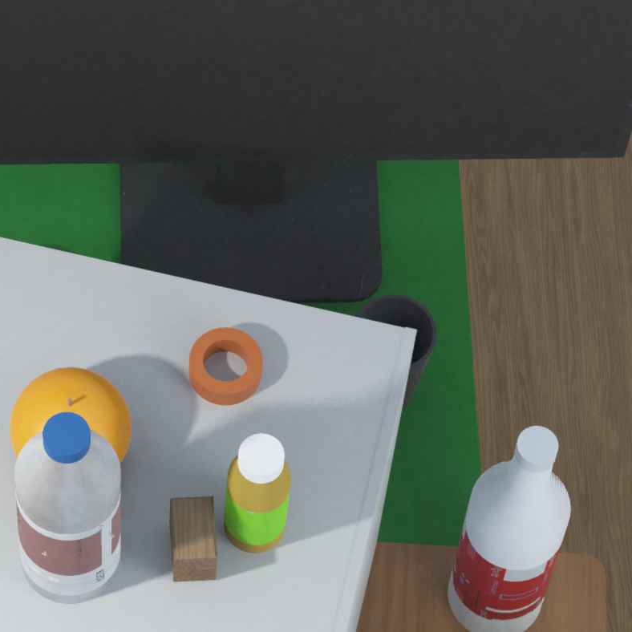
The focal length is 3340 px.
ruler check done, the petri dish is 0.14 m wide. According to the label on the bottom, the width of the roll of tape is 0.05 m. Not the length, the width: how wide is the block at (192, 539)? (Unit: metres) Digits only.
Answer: 0.03
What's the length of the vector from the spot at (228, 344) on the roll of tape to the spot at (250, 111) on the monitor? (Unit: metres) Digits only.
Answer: 0.39
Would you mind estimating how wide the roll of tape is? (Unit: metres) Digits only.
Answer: 0.05
